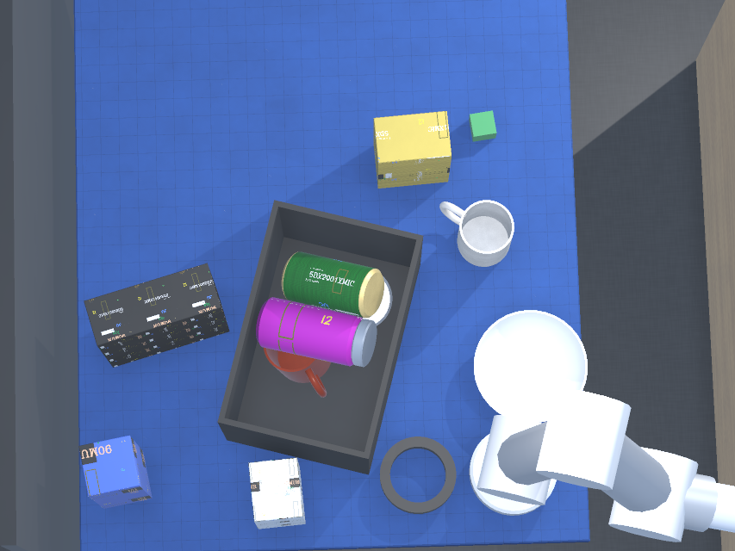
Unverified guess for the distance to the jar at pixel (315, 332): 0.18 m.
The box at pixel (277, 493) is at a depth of 3.43 m.
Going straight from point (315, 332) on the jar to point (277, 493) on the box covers 0.22 m.
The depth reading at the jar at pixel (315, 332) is 3.4 m.
